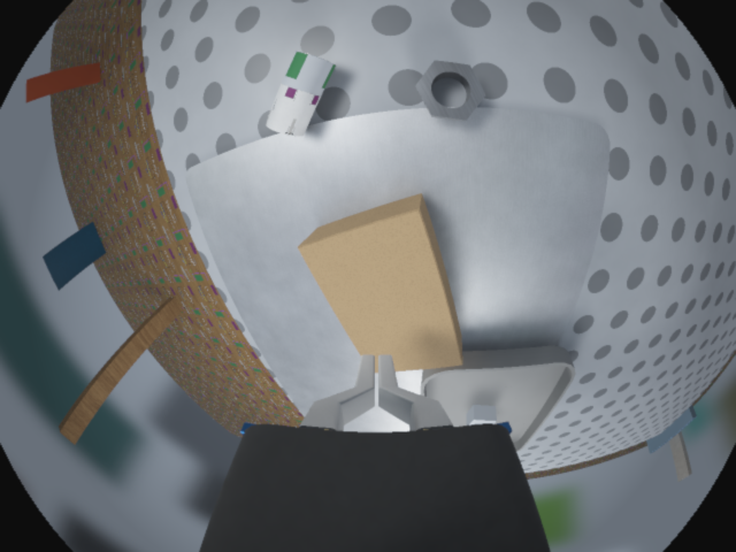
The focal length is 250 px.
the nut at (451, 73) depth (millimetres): 96
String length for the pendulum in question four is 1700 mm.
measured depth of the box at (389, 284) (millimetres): 153
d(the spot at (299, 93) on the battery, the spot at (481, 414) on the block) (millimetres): 346
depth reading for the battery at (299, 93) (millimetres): 110
